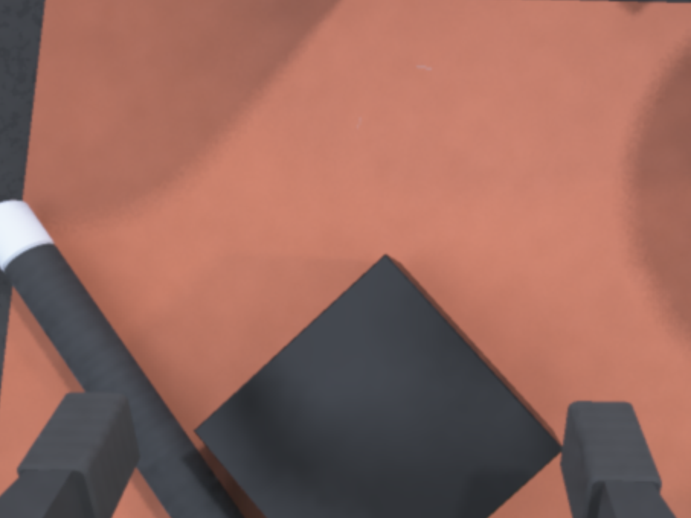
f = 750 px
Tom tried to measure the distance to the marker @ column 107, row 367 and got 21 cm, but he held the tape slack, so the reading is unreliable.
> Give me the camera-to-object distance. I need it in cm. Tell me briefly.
Somewhere near 17 cm.
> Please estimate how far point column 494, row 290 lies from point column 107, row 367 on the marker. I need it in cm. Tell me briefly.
Around 9 cm.
